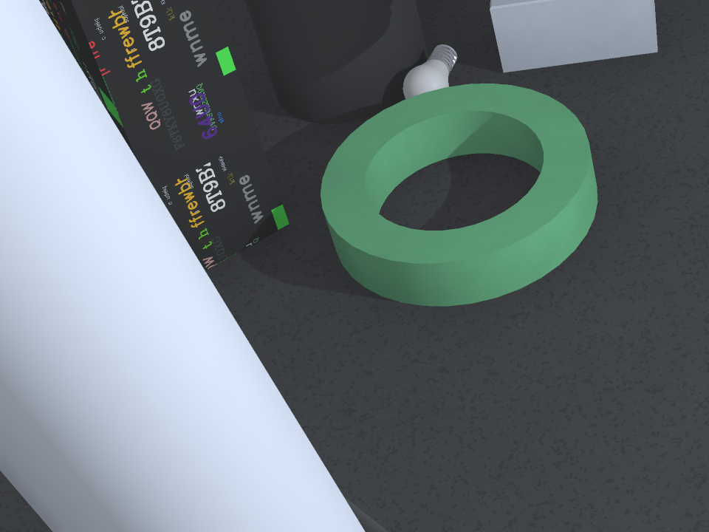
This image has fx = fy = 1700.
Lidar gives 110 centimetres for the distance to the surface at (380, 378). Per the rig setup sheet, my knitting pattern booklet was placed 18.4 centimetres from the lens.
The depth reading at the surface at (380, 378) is 110 centimetres.
